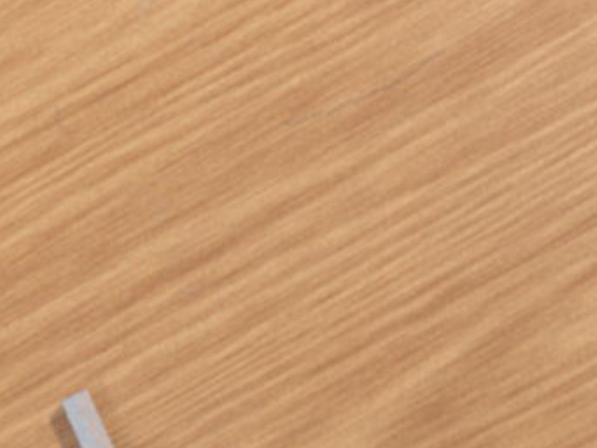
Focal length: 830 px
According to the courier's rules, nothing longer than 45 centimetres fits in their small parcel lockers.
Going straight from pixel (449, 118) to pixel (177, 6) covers 5 centimetres.
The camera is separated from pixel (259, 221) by 13 centimetres.
